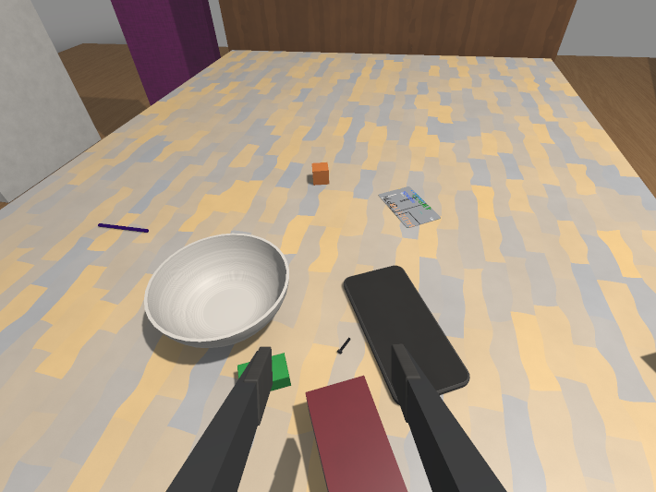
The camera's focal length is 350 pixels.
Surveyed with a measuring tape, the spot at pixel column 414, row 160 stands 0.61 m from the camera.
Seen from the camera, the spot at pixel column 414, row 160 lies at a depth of 0.61 m.
